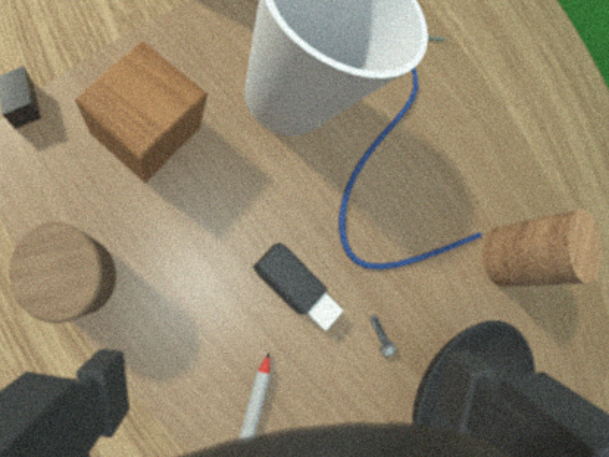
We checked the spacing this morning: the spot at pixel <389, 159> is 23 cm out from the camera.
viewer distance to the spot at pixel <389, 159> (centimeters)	23
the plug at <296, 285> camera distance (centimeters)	18.3
